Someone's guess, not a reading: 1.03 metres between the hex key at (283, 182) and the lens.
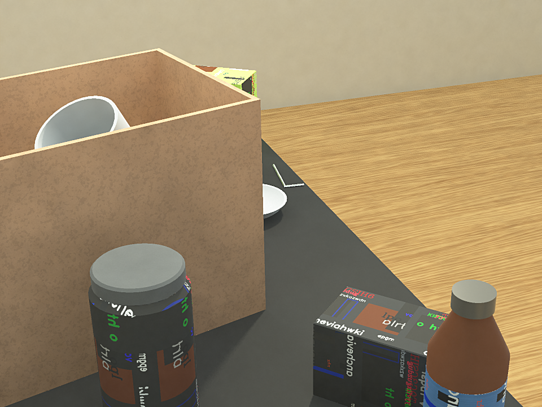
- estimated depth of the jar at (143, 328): 0.64 metres
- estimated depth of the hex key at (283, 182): 1.13 metres
